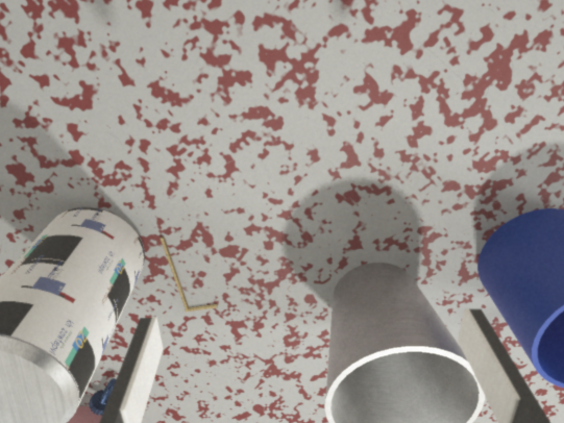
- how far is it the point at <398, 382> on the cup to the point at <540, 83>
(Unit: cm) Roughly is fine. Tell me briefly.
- Around 20 centimetres.
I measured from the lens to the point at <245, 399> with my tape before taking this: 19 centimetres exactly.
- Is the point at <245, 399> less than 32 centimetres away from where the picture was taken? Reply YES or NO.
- YES
